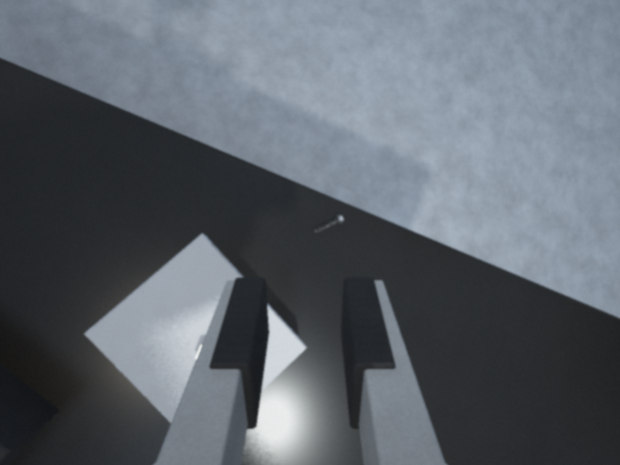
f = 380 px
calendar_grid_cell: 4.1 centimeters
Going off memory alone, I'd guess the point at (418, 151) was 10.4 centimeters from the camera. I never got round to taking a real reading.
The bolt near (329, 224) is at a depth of 23.9 centimeters.
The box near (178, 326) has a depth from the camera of 19.5 centimeters.
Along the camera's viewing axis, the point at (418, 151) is 109.9 centimeters out.
